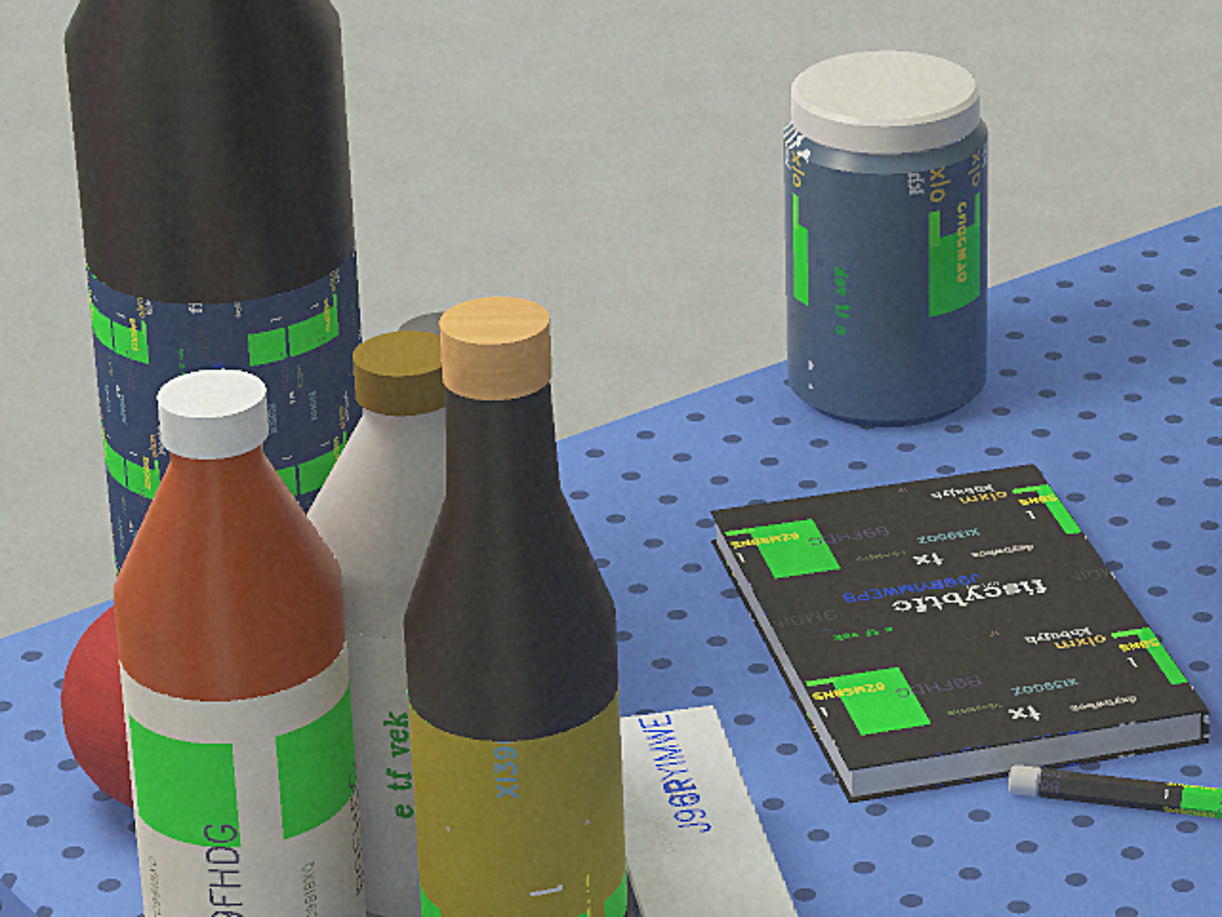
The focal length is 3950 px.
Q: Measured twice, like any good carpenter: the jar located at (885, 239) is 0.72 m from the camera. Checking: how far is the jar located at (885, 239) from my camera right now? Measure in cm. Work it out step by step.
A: Distance ~ 72.0 cm (as stated)
There's nothing to calculate: the depth is 72.0 cm.
